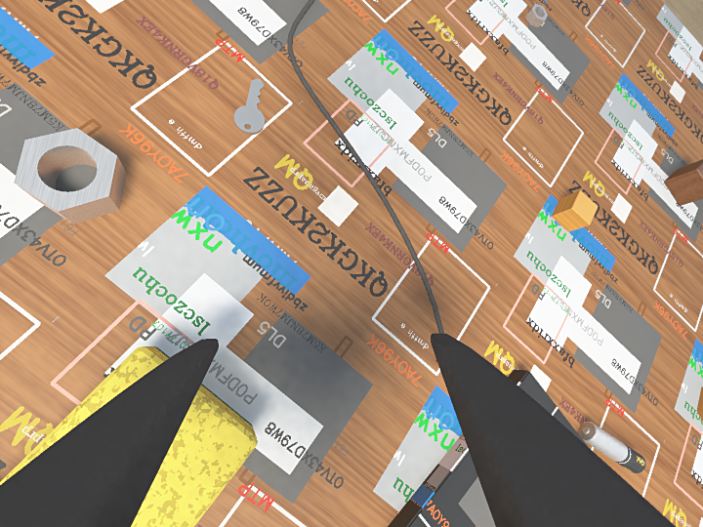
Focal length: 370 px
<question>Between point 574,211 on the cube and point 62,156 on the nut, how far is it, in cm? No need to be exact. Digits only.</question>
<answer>33</answer>
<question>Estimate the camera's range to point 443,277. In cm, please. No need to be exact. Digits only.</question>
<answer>26</answer>
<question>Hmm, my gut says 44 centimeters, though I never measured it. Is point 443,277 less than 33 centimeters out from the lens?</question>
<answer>yes</answer>
